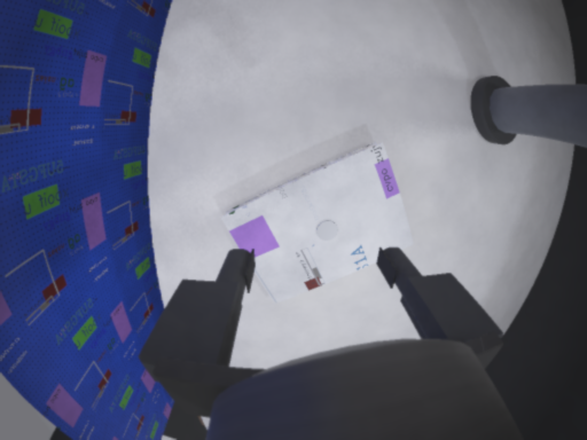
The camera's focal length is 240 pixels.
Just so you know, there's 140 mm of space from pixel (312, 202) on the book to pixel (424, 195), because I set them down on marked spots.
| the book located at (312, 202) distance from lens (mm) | 230 |
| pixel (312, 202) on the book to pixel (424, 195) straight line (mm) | 140 |
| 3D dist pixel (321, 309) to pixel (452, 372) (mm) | 298 |
